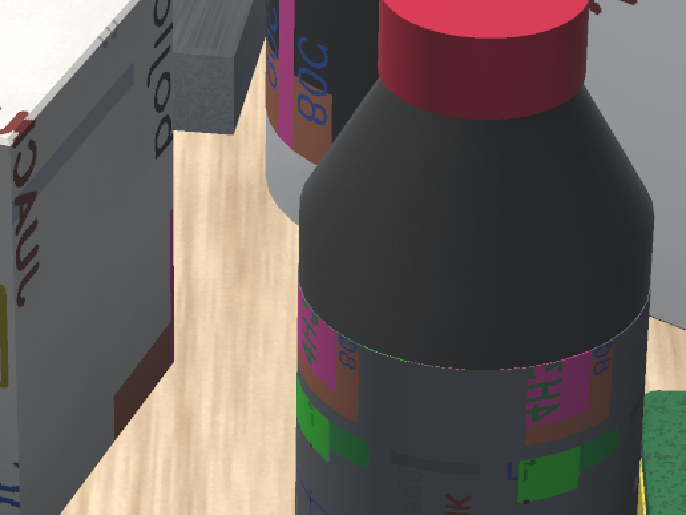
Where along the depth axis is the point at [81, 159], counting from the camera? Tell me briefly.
Maybe 664 mm.
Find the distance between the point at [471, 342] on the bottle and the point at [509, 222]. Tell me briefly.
I get 18 mm.
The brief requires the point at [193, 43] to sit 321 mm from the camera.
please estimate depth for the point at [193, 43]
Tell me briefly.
Depth: 823 mm.
